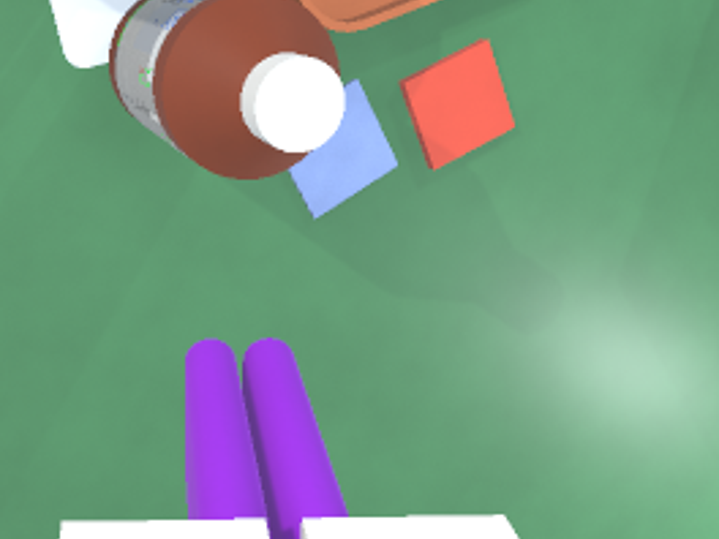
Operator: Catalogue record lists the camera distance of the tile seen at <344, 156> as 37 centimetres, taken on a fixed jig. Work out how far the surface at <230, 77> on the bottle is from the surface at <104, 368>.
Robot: Approx. 16 centimetres.
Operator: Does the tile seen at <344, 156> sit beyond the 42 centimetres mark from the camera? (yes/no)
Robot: No.
